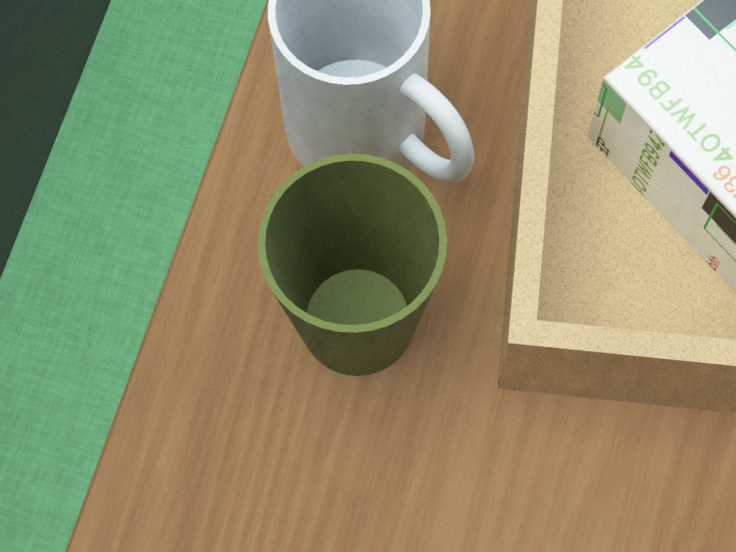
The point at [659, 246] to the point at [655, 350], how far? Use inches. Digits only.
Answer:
4
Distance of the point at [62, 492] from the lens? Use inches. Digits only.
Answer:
57.2
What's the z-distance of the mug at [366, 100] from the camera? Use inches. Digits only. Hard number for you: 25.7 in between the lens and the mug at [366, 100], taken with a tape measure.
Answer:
25.7
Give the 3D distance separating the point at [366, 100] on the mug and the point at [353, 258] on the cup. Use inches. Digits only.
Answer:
3.4
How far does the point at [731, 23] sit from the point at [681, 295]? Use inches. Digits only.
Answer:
4.6
